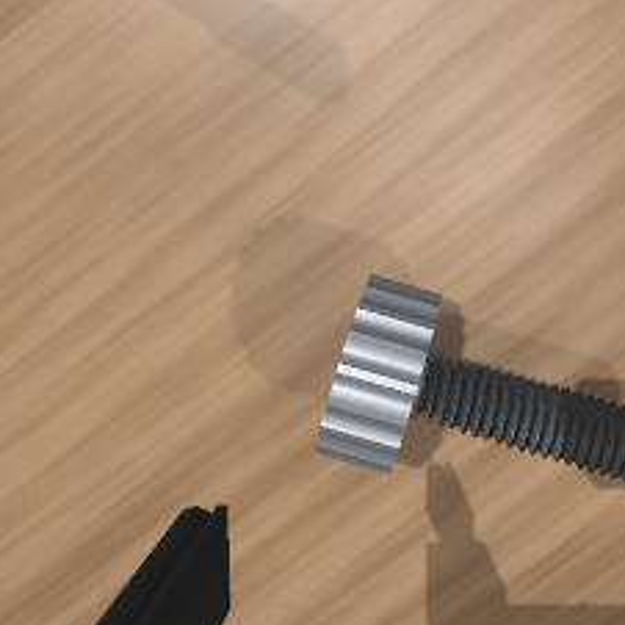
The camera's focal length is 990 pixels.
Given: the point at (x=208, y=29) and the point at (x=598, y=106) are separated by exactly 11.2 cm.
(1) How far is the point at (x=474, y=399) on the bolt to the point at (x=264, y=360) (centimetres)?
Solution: 6.8
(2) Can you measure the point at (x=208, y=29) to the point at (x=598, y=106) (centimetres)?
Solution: 11.2
